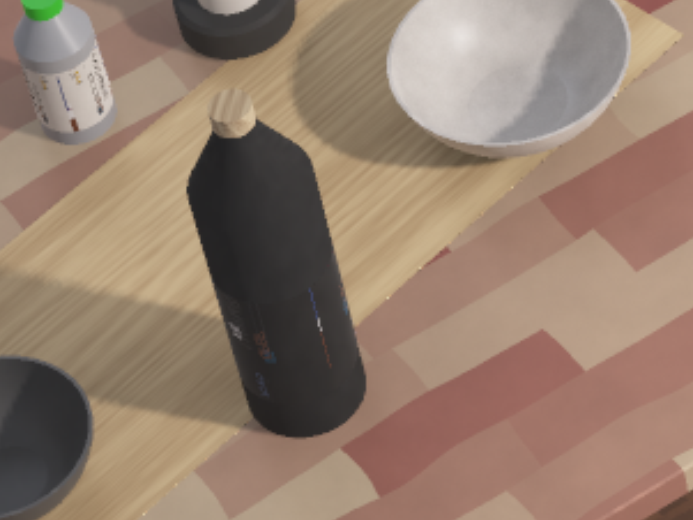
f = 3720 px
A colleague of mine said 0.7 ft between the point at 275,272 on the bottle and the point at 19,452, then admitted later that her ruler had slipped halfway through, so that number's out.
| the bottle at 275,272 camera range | 8.3 ft |
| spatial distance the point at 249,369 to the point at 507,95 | 1.2 ft |
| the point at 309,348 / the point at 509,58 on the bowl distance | 1.2 ft |
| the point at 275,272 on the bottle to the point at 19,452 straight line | 0.9 ft |
